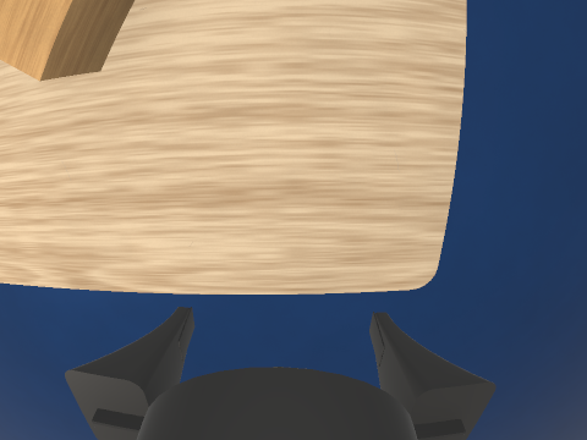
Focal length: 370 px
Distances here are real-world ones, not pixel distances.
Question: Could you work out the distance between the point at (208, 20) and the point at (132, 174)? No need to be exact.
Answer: Approximately 8 centimetres

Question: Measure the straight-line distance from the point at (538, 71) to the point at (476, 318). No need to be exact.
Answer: Approximately 15 centimetres

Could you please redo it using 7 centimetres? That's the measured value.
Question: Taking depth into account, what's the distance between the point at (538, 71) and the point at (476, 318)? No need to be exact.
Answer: 7 centimetres

